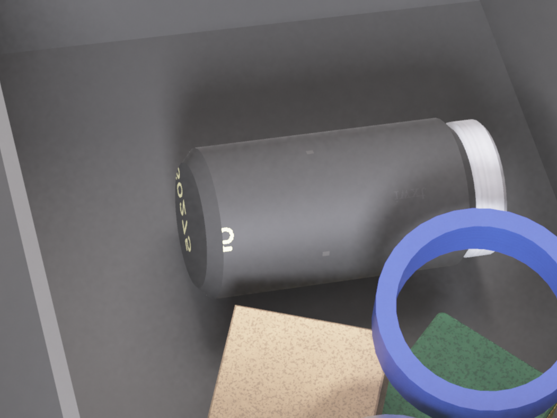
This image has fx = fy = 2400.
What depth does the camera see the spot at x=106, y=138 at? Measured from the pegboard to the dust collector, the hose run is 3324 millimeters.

around 1165 millimeters

